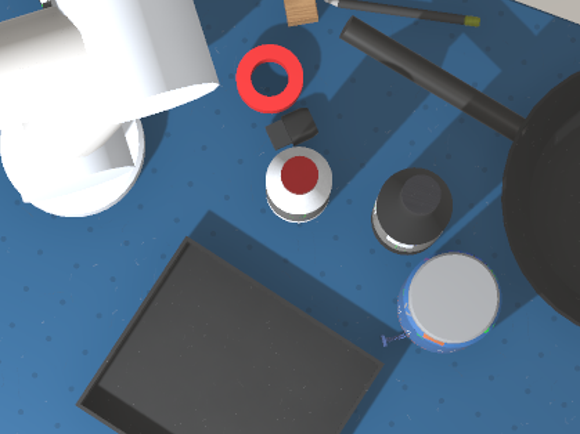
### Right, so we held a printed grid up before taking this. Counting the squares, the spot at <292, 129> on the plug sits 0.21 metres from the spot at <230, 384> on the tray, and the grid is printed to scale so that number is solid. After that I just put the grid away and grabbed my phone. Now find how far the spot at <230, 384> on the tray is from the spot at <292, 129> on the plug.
It comes to 0.21 metres.

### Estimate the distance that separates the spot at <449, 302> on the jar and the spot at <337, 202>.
Straight line: 0.18 metres.

